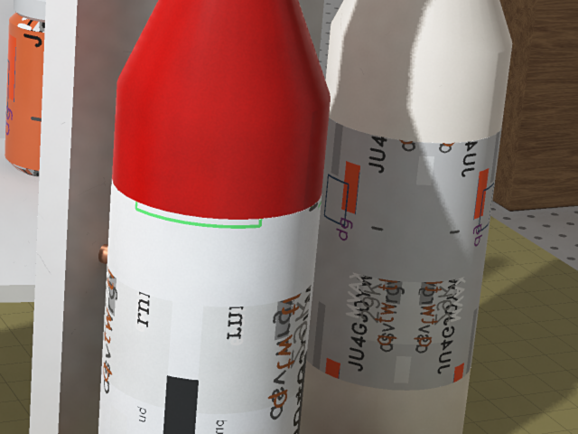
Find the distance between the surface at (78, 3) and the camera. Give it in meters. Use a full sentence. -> Measured from the camera, the surface at (78, 3) is 0.667 m away.
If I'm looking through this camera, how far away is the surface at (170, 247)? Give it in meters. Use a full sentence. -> The distance from the camera to the surface at (170, 247) is 0.606 m.
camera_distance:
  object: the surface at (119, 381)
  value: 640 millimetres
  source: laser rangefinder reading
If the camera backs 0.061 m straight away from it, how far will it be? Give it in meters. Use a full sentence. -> That would be 0.701 m.
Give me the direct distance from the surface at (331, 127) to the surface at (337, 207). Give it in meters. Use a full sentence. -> The direct distance between the surface at (331, 127) and the surface at (337, 207) works out to 0.033 m.
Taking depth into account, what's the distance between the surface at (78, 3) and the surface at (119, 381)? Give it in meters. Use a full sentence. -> The surface at (78, 3) and the surface at (119, 381) are 0.146 m apart.
